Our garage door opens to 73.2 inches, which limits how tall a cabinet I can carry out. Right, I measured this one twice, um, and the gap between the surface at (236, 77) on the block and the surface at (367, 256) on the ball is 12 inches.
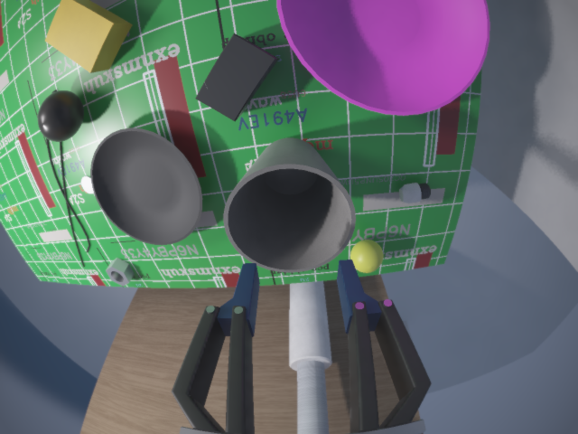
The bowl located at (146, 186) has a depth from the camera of 14.1 inches.
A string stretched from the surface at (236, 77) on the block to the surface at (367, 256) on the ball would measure 12 inches.
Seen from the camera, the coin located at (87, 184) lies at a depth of 14 inches.
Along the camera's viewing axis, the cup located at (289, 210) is 13.5 inches out.
